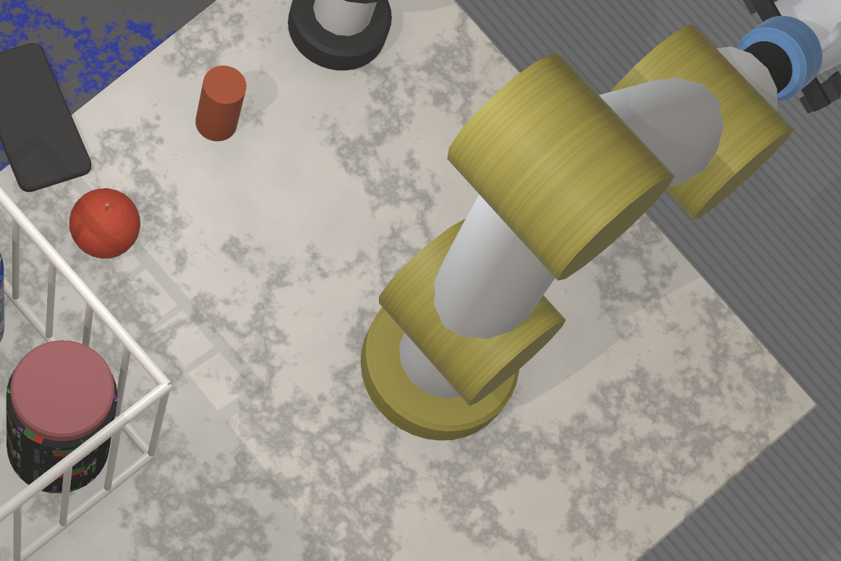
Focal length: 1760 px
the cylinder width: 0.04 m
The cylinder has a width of 0.04 m.
